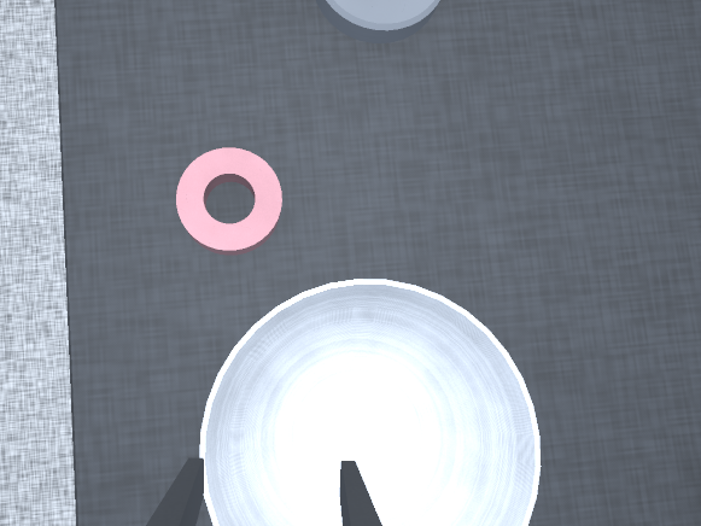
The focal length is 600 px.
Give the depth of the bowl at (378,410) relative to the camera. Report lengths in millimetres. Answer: 378 mm
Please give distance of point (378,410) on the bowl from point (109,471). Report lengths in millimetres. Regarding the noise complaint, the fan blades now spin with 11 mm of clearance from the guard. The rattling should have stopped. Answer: 169 mm
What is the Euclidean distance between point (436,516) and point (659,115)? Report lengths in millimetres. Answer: 310 mm
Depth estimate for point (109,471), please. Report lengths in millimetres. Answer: 352 mm
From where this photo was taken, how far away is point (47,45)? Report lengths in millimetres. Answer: 1036 mm
